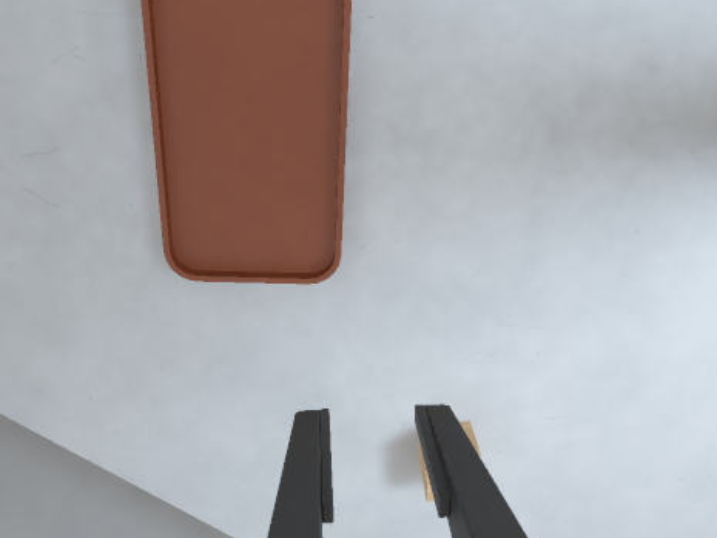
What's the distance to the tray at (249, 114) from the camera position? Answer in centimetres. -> About 36.5cm
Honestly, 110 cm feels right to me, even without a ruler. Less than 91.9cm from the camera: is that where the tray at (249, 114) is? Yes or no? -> Yes
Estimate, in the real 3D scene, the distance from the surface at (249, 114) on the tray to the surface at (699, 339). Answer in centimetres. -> About 34.1cm
